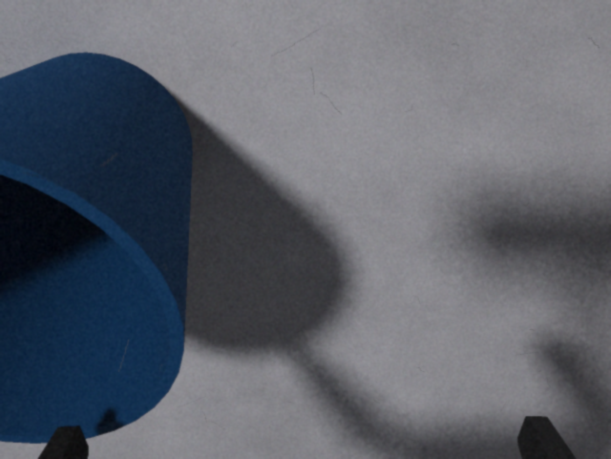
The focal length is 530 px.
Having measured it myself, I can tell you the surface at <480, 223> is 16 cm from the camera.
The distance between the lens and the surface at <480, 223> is 16 cm.
